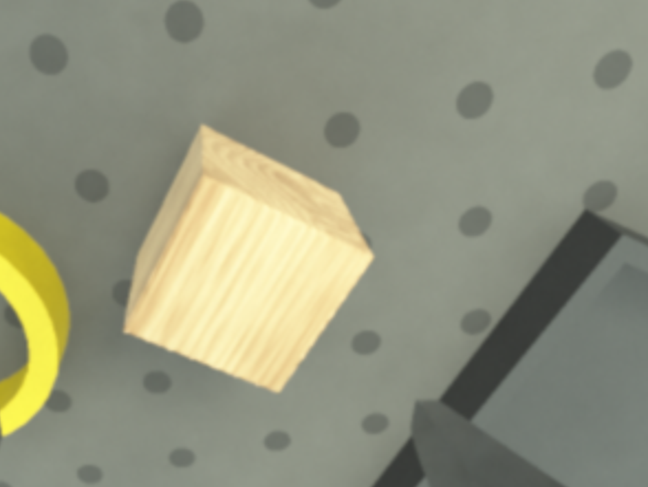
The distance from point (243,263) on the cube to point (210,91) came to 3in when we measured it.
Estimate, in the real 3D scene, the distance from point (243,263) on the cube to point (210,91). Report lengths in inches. 3in
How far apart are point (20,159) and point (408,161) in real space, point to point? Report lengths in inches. about 6.1in
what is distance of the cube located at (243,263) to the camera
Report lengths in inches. about 8.1in
